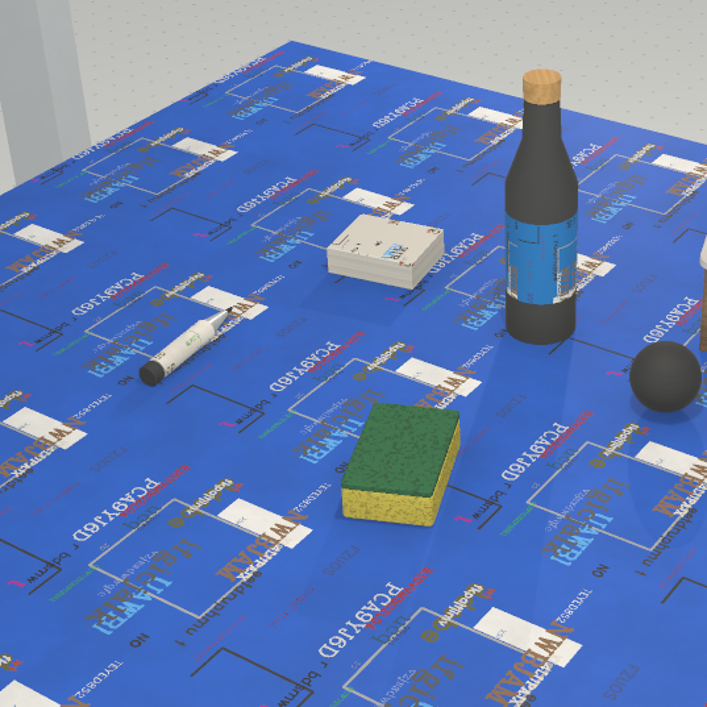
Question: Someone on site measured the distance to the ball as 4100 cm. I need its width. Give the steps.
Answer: 4100 cm can't be right, so I'll go by the picture.
Distance from the camera ≈ 127.9 cm
Edges: (629, 377), (701, 377)
Span in the image = 701 - 629 = 72 px
Focal length ≈ 1650 px
Real span = distance from the camera · span in the image / focal length = 127.9 · 72 / 1650 = 5.6 cm
